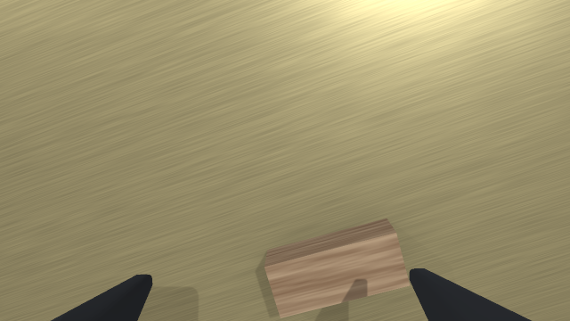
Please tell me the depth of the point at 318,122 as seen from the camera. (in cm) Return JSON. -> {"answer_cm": 22.6}
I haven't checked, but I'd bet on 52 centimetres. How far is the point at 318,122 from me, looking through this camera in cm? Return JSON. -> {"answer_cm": 22.6}
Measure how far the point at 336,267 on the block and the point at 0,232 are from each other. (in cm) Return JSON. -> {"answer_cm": 19}
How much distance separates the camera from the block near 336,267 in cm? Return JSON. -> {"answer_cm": 21.5}
